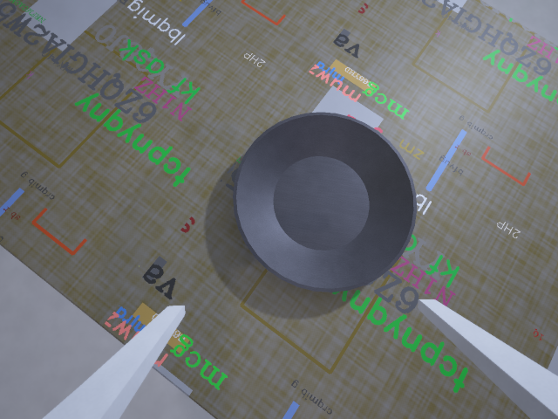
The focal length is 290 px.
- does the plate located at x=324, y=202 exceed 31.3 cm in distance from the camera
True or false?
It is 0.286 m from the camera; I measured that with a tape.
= False
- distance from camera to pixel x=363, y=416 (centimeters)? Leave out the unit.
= 25.1
